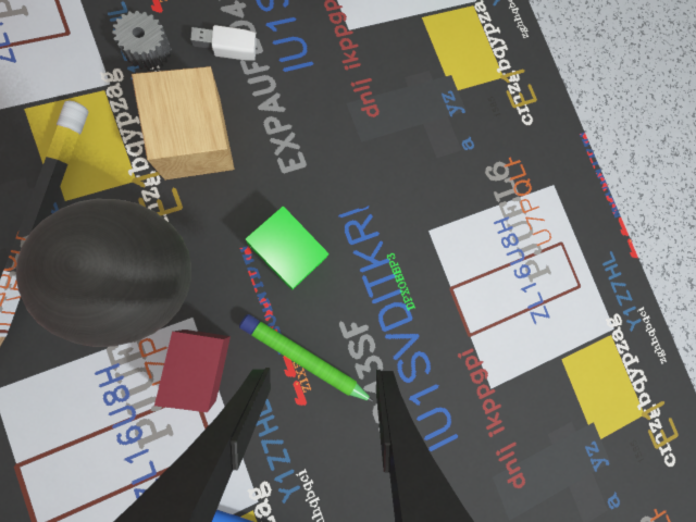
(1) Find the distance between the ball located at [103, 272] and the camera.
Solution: approximately 15.1 cm
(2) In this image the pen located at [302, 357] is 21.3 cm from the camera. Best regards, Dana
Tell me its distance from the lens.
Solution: 21.3 cm
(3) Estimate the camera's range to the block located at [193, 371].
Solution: approximately 18.8 cm
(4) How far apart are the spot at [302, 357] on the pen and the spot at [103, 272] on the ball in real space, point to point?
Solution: approximately 10.4 cm
